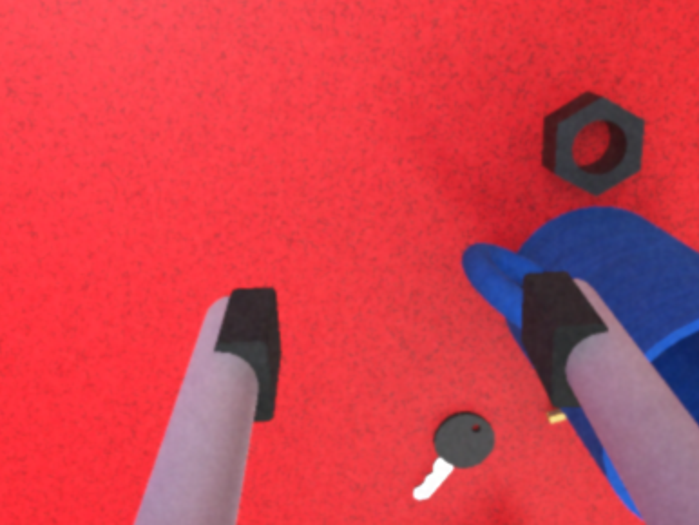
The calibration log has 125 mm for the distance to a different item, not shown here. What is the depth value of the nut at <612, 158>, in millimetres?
Maybe 302 mm.

